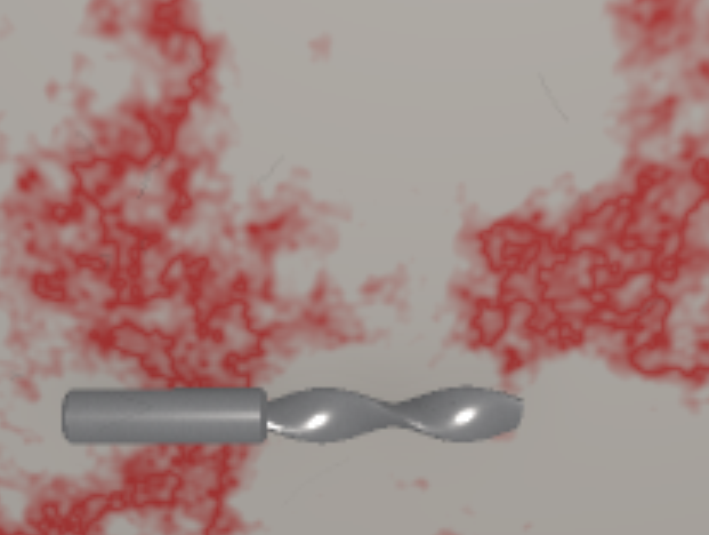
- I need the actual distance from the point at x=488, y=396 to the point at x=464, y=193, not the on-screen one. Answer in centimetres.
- Just about 4.5 centimetres.
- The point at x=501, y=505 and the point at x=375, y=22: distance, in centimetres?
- Around 11.8 centimetres.
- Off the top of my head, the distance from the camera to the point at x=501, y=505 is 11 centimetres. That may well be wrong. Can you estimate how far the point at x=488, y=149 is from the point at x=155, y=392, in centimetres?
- 8.9 centimetres
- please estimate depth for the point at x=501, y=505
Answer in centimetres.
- It's roughly 22.9 centimetres from the lens.
